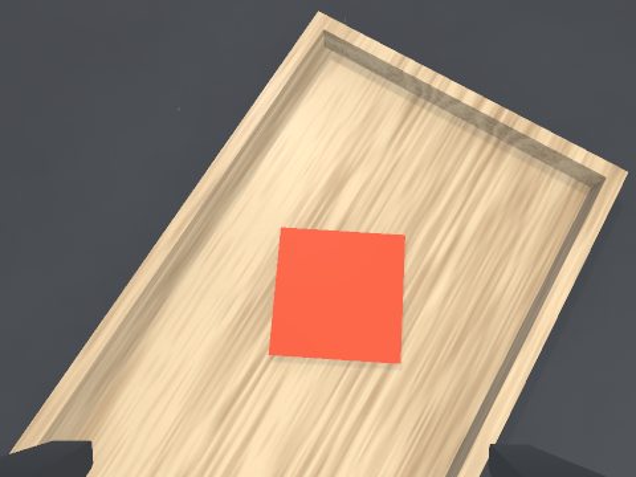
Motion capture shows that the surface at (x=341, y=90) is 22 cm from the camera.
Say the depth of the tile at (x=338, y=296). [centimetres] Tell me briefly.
19.5 centimetres from the camera.
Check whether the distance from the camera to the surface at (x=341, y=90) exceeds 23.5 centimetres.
no
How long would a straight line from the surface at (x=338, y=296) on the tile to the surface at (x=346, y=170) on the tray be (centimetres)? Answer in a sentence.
It comes to 5.7 centimetres.
